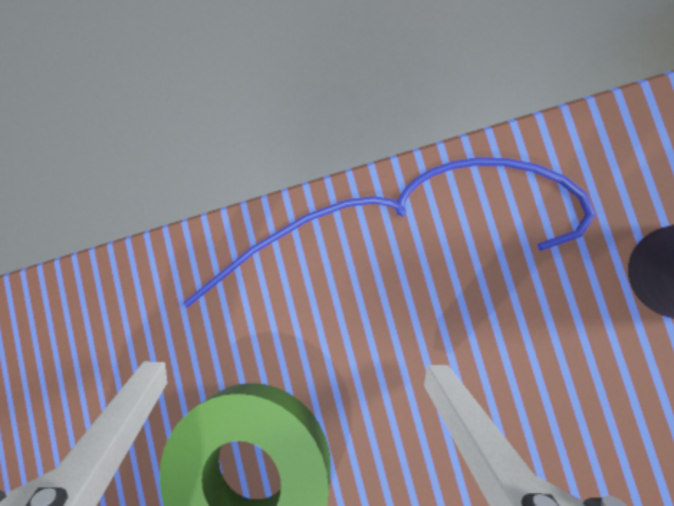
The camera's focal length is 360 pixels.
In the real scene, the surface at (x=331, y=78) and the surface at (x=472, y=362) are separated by 868 mm, point to point.
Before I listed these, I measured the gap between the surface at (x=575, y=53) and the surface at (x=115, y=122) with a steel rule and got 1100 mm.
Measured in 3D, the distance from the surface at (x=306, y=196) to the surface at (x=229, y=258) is 46 mm.
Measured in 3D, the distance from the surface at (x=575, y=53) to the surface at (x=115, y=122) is 1100 mm.
